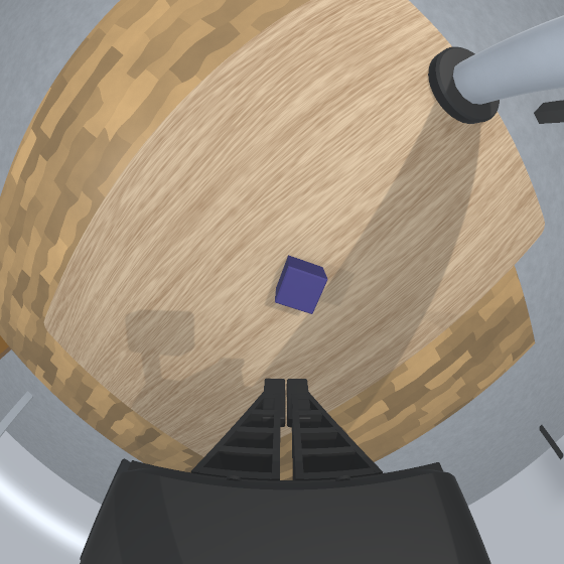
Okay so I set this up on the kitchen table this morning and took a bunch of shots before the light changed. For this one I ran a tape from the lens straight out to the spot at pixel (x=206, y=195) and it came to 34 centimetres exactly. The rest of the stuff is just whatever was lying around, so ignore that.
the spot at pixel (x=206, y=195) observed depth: 34 centimetres
